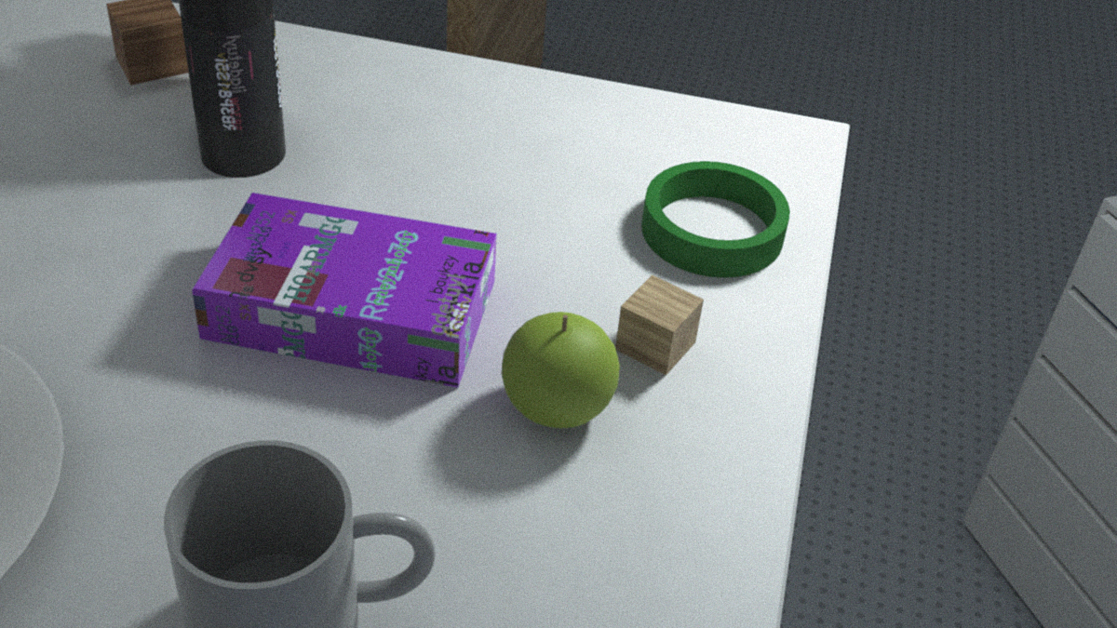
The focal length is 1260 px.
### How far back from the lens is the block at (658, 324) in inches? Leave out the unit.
28.3

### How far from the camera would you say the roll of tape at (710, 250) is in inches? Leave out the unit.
31.2

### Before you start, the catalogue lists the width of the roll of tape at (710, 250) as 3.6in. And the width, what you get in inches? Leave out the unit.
3.6

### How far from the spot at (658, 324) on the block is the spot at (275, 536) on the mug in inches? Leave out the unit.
9.7

